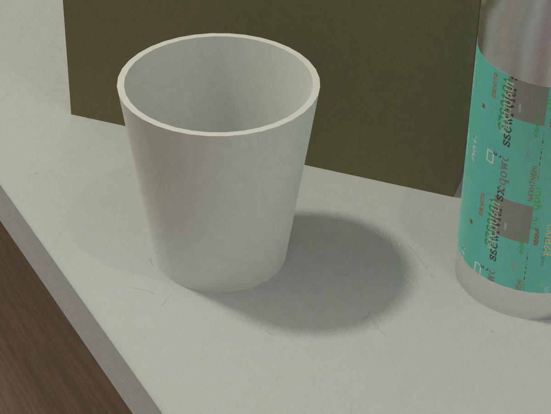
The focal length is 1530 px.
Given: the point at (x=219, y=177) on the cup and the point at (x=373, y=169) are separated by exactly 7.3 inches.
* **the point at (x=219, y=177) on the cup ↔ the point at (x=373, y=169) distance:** 7.3 inches.
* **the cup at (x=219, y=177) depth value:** 33.3 inches.
